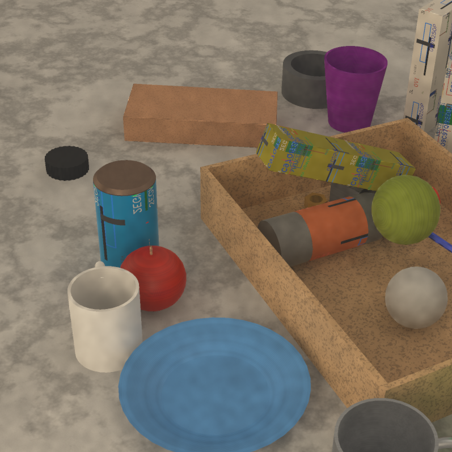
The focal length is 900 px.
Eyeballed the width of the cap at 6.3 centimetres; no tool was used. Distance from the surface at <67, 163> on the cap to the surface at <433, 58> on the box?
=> 51 centimetres.
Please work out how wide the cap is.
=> 5.4 centimetres.
